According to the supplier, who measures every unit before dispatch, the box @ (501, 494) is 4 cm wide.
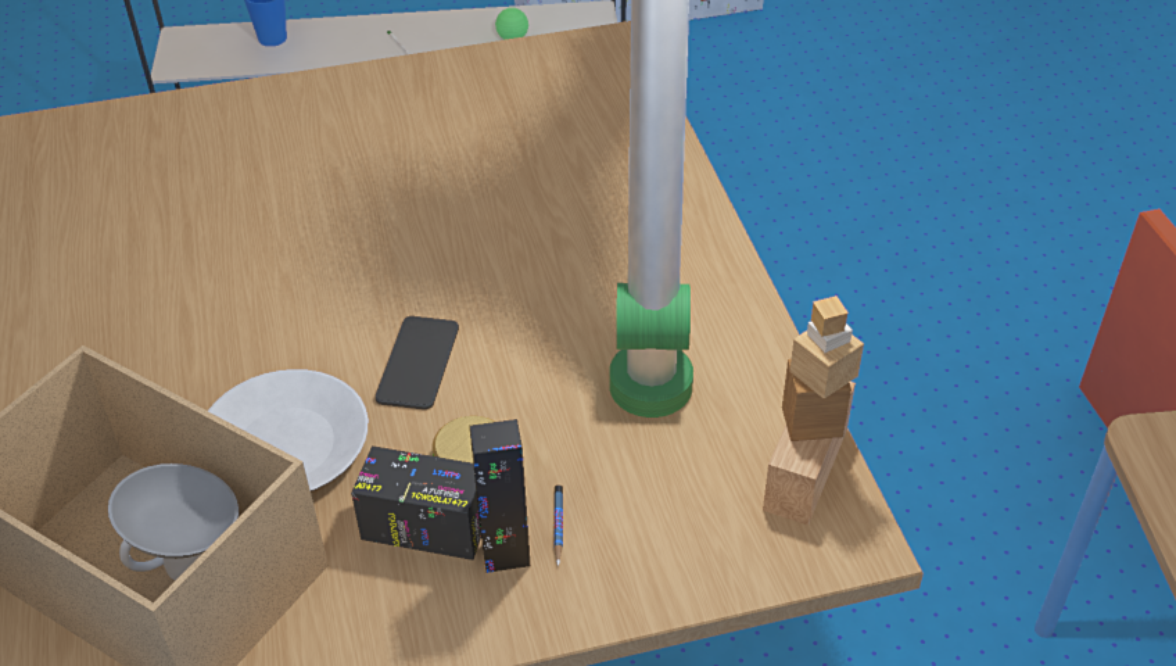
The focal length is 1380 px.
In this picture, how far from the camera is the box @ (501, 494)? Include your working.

True span = 4.0 cm (your figure)
Edge pixels: (477, 498), (525, 493)
Span in the image = sqrt((525 - 477)**2 + (498 - 493)**2) = 48 px
Depth = focal length * true span / span in the image = 1380 * 4.0 / 48 = 115.0 cm
